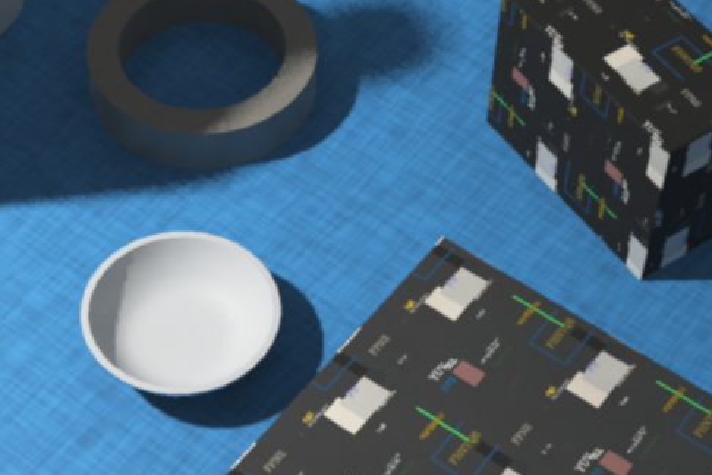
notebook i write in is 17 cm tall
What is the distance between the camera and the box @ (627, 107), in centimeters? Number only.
81.8
